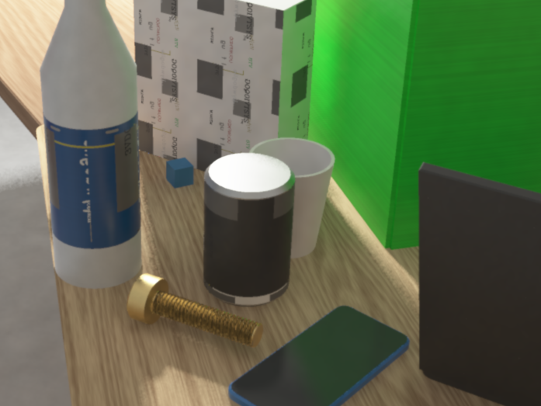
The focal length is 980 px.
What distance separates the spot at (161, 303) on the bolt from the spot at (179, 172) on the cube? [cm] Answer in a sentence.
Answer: In the real scene, the spot at (161, 303) on the bolt and the spot at (179, 172) on the cube are separated by 23.2cm, point to point.
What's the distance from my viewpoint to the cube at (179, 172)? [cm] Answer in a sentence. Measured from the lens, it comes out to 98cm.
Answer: The z-distance from the camera to the cube at (179, 172) is 98cm.
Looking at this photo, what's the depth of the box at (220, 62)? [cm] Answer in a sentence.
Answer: In camera coordinates, the box at (220, 62) has a depth of 94.8cm.
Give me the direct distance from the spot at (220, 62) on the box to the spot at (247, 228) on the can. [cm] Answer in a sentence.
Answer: The straight-line distance between the spot at (220, 62) on the box and the spot at (247, 228) on the can is 23.6cm.
